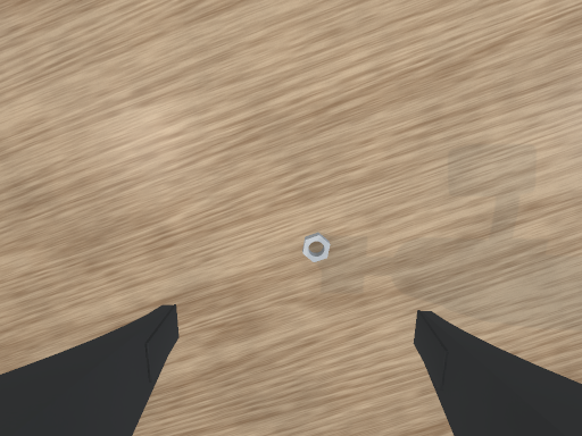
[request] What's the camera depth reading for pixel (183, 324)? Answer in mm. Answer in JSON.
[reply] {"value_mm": 273}
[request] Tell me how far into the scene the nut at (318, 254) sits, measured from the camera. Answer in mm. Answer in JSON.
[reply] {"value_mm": 254}
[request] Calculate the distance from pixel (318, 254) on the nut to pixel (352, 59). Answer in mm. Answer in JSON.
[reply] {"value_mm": 146}
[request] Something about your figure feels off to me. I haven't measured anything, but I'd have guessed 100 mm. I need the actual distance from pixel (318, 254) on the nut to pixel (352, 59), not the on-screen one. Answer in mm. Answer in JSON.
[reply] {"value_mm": 146}
